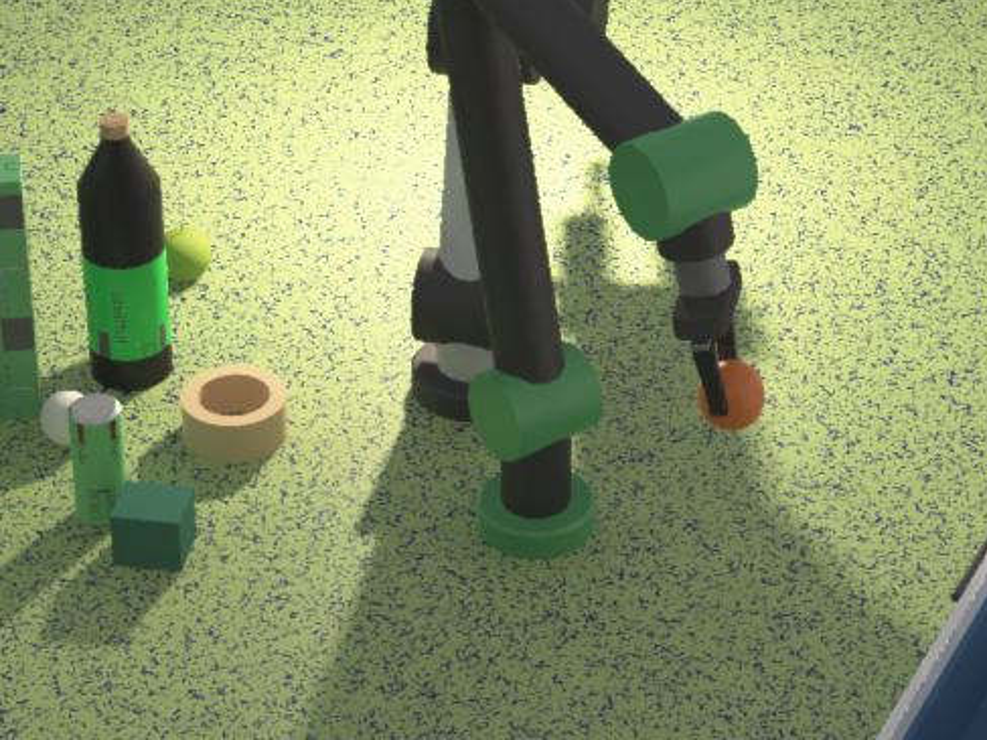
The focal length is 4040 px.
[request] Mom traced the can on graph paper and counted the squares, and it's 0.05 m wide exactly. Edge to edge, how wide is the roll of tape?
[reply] 0.11 m
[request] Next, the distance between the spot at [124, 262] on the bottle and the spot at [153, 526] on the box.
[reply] 0.33 m
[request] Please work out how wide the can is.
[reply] 0.05 m
